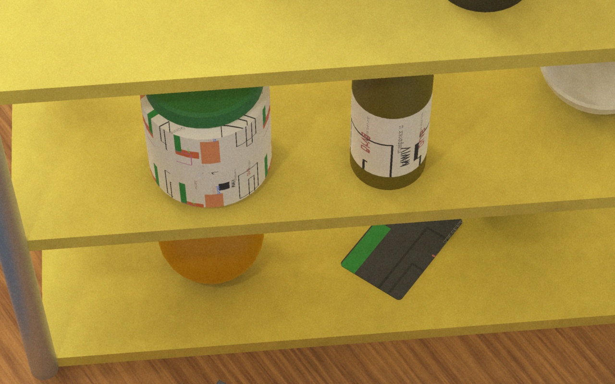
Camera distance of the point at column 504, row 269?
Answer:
129 centimeters.
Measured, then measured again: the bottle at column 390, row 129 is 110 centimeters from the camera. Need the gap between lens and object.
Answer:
110 centimeters.
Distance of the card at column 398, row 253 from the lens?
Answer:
131 centimeters.
